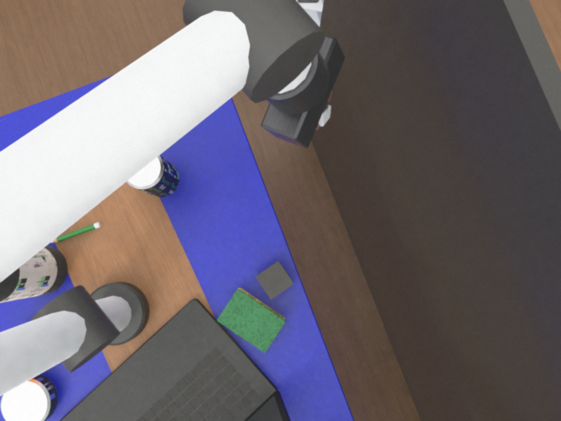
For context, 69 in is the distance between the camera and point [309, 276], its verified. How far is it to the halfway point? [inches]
34.5 in
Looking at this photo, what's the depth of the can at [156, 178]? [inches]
about 29.1 in
